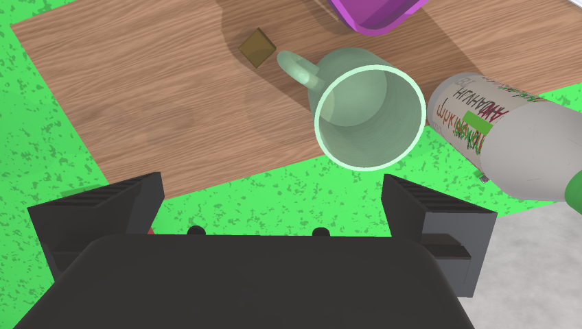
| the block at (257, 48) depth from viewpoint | 0.278 meters |
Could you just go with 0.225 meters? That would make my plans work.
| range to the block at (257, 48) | 0.278 meters |
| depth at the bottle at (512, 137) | 0.208 meters |
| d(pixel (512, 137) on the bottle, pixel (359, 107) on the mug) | 0.138 meters |
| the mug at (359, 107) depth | 0.32 meters |
